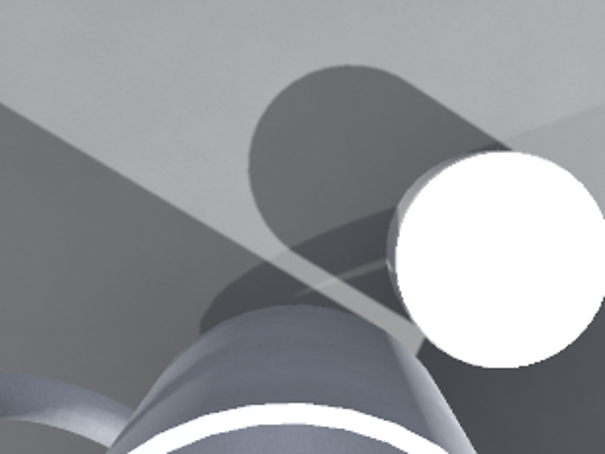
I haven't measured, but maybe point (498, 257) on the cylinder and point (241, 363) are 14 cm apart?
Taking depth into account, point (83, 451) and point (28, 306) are 3.9 cm apart.
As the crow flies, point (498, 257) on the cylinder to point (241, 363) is 7.6 cm.
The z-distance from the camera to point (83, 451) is 26.9 cm.
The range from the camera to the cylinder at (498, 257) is 24.1 cm.
